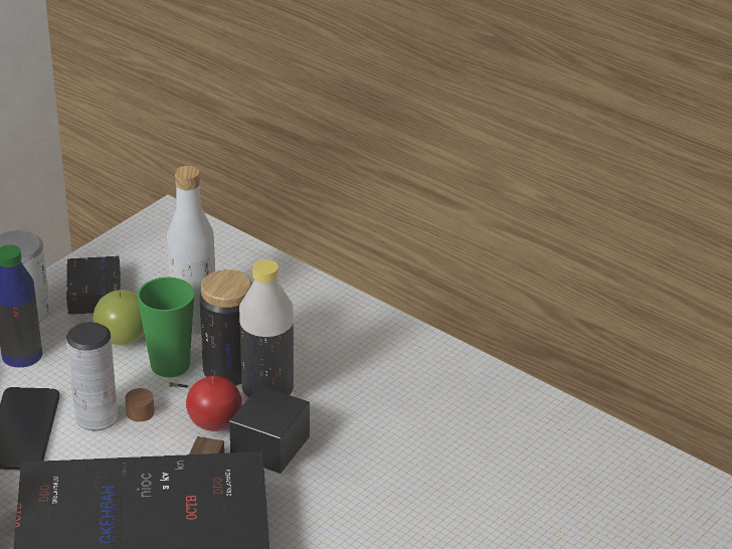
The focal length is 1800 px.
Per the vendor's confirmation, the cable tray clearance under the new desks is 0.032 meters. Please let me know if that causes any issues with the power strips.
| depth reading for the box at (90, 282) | 2.4 meters |
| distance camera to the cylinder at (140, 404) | 2.2 meters |
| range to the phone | 2.2 meters |
